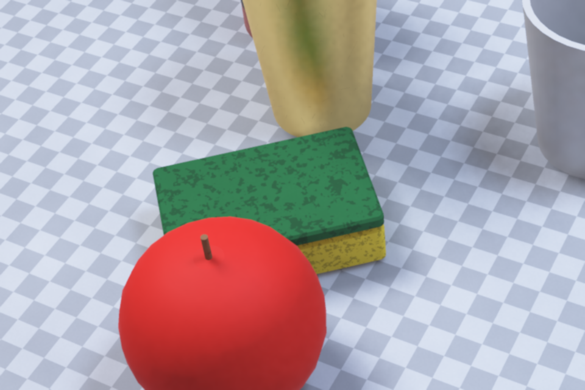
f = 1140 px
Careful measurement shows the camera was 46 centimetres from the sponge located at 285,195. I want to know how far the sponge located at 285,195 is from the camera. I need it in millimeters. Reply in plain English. The camera is 460 millimetres from the sponge located at 285,195.
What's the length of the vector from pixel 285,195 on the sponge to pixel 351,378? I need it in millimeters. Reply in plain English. Straight line: 79 millimetres.
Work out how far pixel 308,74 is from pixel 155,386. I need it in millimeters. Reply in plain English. 161 millimetres
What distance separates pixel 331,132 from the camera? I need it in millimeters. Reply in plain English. 483 millimetres from the camera.
